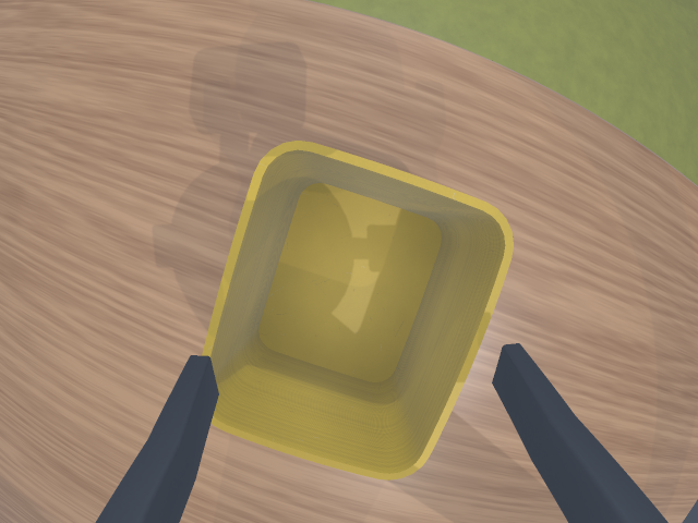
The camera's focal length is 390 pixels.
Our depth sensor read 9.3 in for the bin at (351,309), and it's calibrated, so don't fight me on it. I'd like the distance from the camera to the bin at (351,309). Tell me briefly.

9.3 in from the camera.

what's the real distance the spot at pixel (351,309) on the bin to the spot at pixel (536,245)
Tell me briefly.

5.1 in

